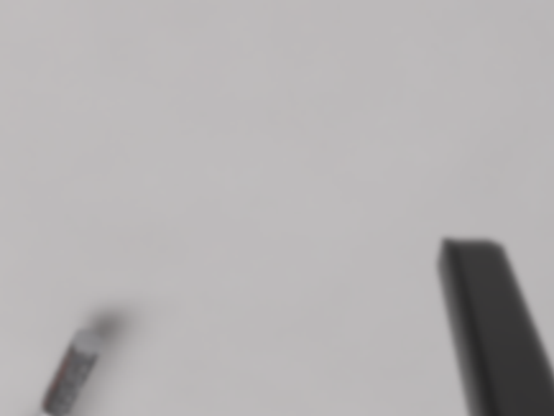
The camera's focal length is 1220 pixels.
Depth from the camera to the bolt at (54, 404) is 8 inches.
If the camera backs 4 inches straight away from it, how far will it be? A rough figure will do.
Going by the figure you gave, it's 12 inches.
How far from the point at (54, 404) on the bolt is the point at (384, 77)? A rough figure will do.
3 inches
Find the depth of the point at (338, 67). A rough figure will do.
6 inches from the camera.
